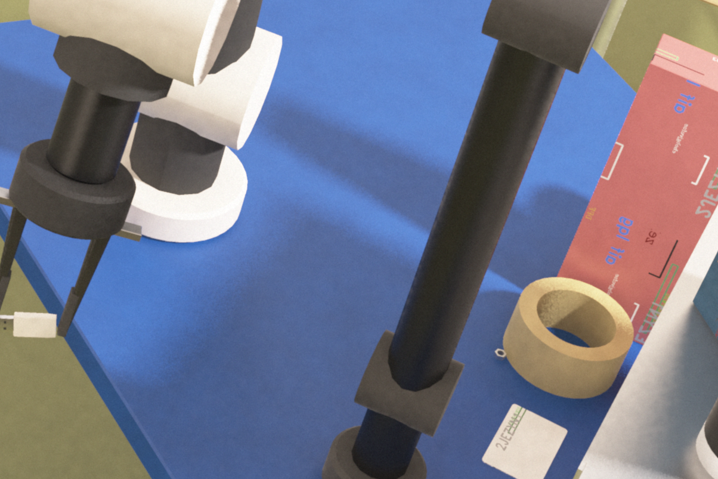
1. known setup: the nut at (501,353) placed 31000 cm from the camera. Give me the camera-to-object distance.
That 31000 cm doesn't fit this picture. I'd estimate 184 cm.
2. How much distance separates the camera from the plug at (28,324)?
About 146 cm
